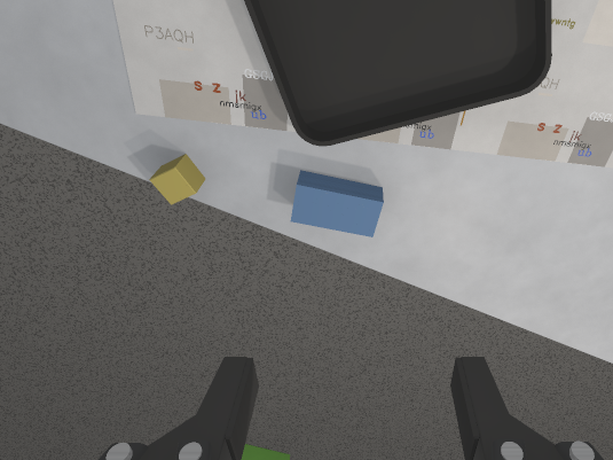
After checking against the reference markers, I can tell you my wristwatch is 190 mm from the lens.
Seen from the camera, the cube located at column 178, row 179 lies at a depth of 419 mm.
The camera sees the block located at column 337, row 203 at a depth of 413 mm.
